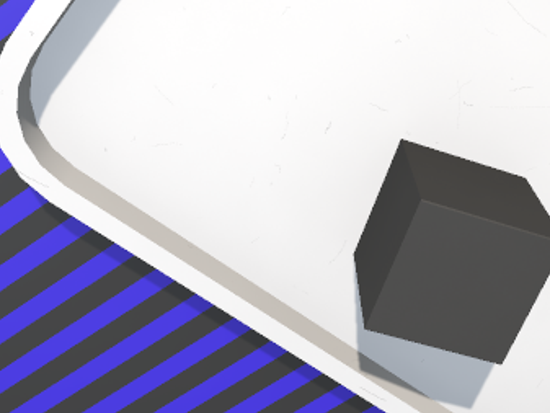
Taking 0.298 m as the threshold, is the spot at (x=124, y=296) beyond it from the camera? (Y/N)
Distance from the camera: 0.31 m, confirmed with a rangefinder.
Y

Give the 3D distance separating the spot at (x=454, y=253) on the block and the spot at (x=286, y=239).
about 0.073 m

